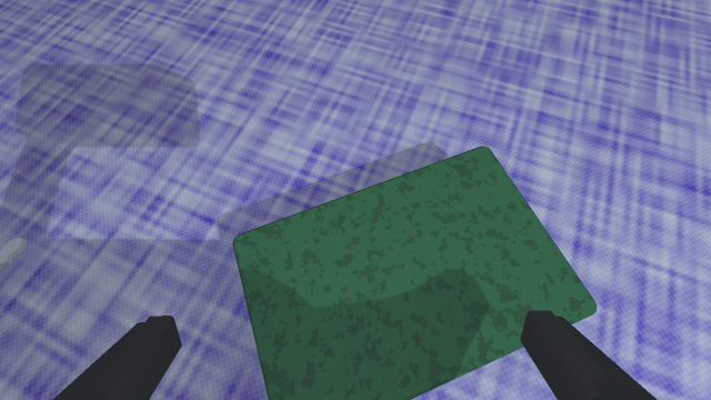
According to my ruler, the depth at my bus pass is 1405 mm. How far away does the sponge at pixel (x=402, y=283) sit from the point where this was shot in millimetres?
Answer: roughly 112 mm
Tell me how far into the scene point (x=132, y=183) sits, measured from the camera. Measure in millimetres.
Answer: roughly 164 mm
